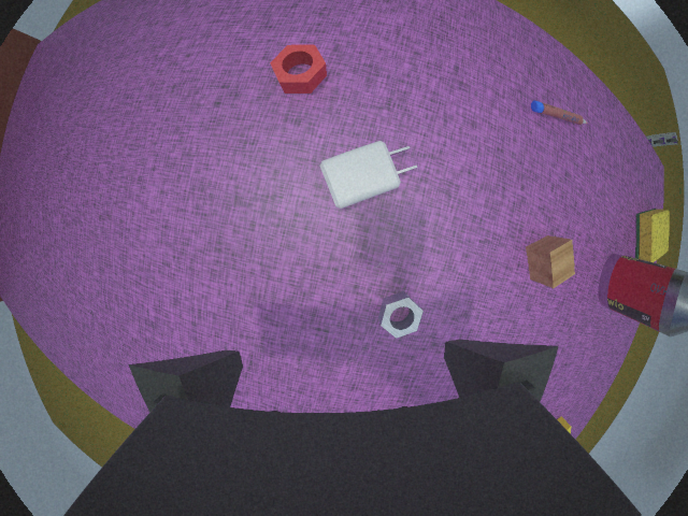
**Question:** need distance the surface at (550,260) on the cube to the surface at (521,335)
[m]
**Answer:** 0.081m

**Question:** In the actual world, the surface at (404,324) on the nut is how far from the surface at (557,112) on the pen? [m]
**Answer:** 0.227m

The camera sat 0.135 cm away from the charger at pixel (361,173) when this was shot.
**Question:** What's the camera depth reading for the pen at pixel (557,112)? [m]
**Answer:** 0.136m

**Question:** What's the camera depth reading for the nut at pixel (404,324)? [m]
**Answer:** 0.166m

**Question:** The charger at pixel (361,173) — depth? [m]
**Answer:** Roughly 0.135m. The 0.135 cm figure must have the wrong number or unit.

